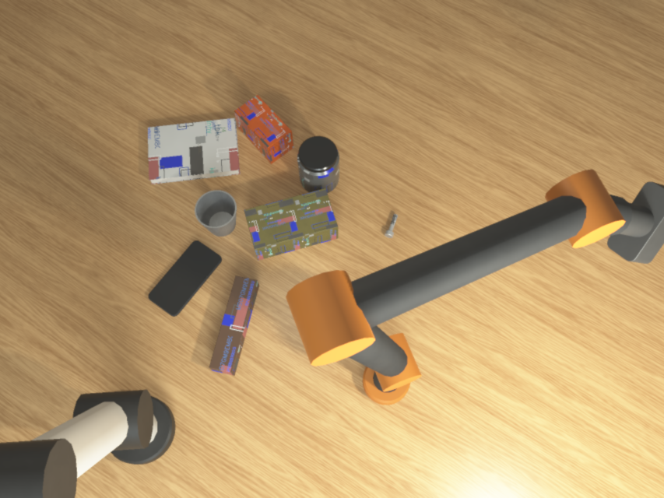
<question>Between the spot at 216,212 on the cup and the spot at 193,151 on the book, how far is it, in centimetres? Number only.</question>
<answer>16</answer>
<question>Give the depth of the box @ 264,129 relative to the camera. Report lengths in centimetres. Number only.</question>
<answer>140</answer>
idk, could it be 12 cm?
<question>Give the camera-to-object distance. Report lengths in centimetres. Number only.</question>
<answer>140</answer>
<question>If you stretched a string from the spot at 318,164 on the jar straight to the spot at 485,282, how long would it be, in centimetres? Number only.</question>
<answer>43</answer>
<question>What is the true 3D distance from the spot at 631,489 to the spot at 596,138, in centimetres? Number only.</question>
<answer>76</answer>
